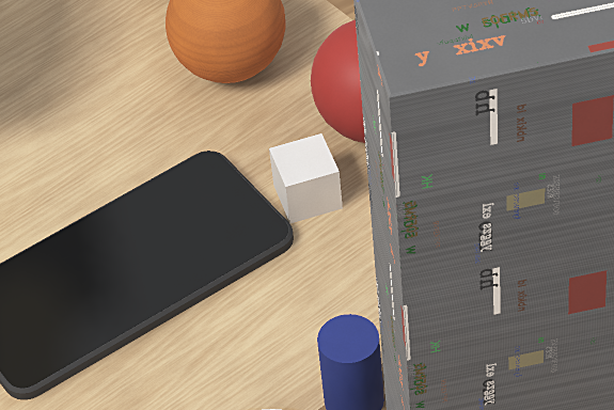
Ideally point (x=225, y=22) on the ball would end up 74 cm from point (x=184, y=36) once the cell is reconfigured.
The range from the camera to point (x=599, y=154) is 76.7 cm.
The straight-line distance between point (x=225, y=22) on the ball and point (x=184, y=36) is 2.4 cm.
